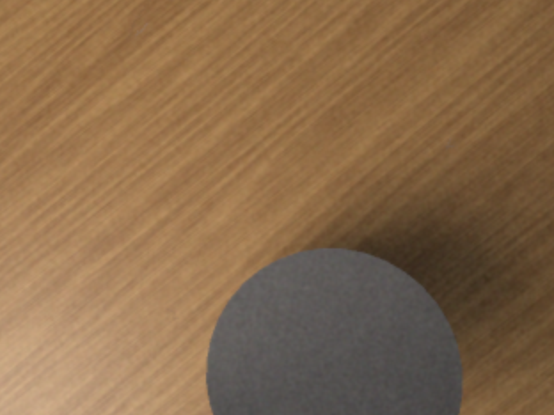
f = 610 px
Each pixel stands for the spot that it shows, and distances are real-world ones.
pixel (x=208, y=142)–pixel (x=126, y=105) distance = 2.5 cm.
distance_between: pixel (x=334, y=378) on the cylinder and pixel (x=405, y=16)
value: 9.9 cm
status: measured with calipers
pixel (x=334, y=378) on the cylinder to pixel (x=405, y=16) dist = 9.9 cm.
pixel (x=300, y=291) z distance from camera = 10.3 cm.
